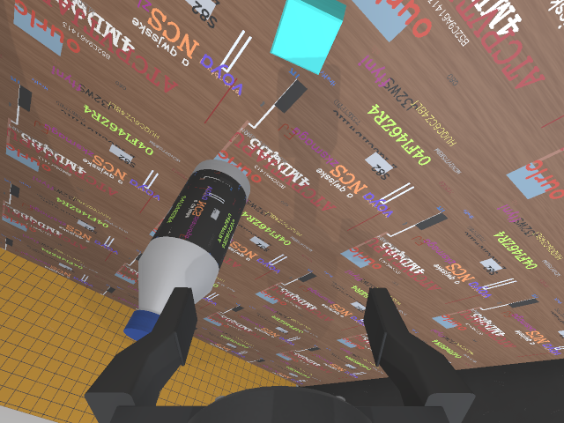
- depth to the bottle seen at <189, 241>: 23.8 cm
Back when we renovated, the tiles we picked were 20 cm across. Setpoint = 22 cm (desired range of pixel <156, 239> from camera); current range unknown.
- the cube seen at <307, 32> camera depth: 17.6 cm
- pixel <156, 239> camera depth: 24.2 cm
